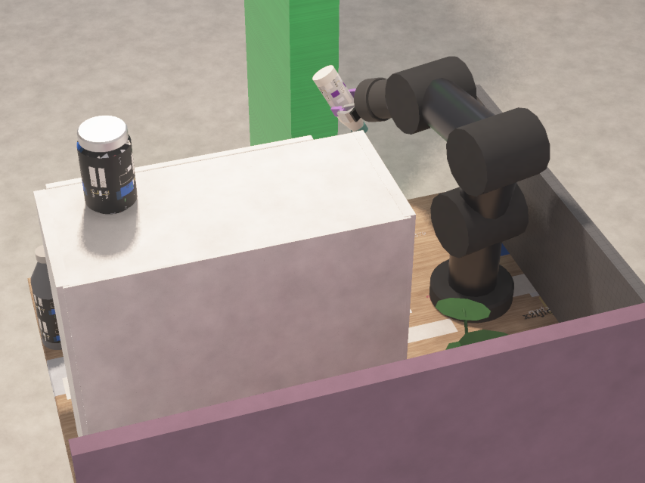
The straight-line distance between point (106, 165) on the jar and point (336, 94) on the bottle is 2.8 feet.
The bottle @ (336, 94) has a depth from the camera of 7.3 feet.
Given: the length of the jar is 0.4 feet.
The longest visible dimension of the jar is 0.4 feet.
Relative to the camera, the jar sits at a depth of 4.9 feet.
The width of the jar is 0.2 feet.
